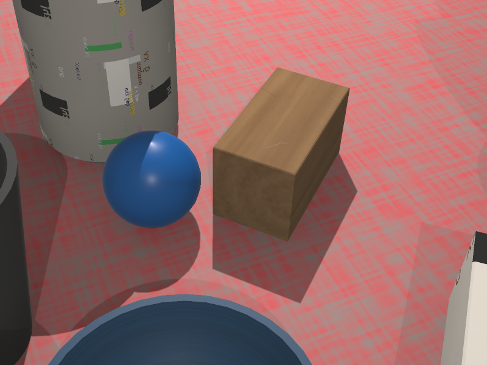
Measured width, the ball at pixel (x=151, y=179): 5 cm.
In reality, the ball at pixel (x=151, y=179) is 5 cm wide.
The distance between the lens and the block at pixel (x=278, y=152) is 34 cm.
